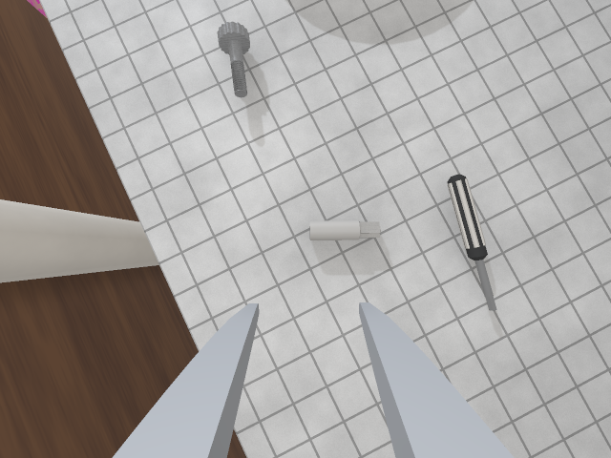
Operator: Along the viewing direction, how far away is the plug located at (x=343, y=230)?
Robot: 7.5 inches
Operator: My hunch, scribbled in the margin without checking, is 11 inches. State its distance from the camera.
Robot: 7.5 inches
